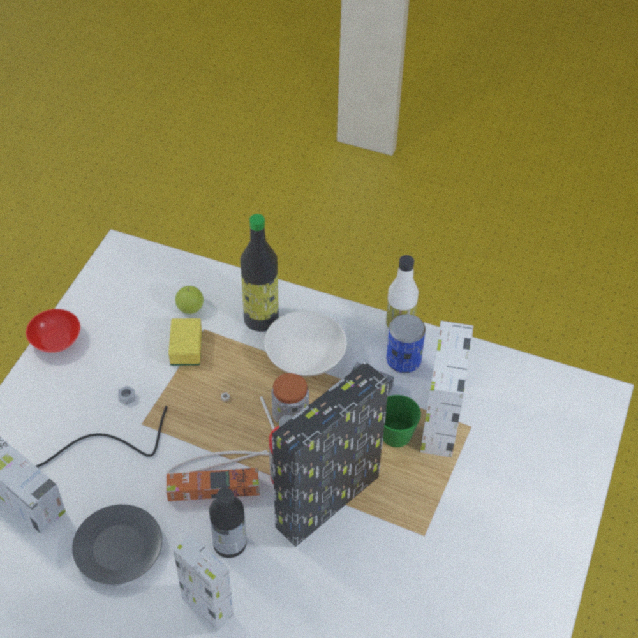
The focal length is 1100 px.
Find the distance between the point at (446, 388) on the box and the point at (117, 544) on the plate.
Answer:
About 0.67 m.
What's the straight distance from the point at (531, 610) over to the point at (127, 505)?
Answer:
Looks like 0.76 m.
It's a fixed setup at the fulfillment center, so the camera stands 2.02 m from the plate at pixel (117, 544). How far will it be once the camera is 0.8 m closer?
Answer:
It works out to 1.22 m.
